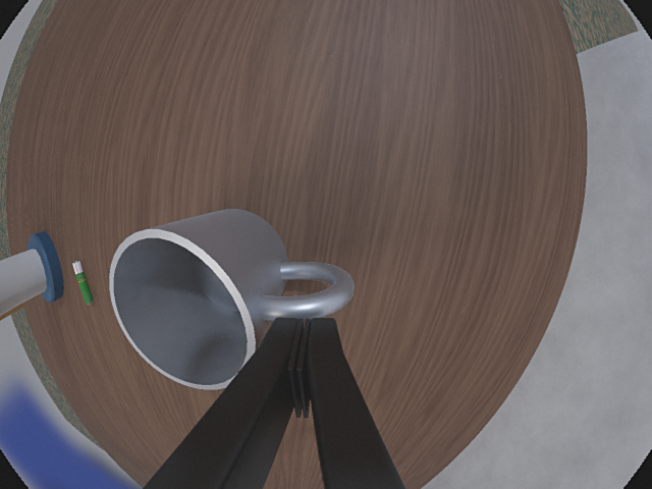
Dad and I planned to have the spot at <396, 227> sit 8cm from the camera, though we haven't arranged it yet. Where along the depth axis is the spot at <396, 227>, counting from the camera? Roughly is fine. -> Around 14cm.
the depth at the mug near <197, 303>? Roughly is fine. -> Around 14cm.
